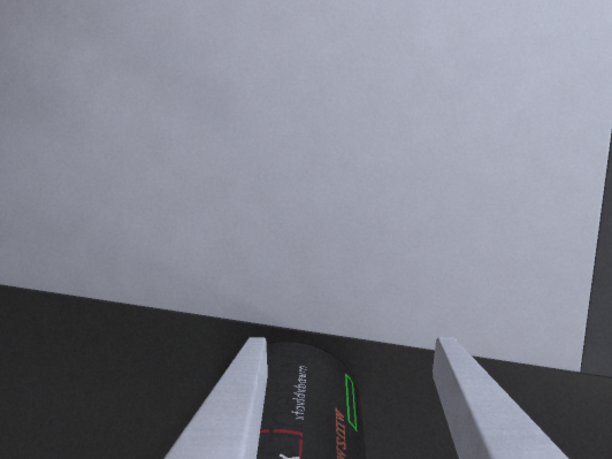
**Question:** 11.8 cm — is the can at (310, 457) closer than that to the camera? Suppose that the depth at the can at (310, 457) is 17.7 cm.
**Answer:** no

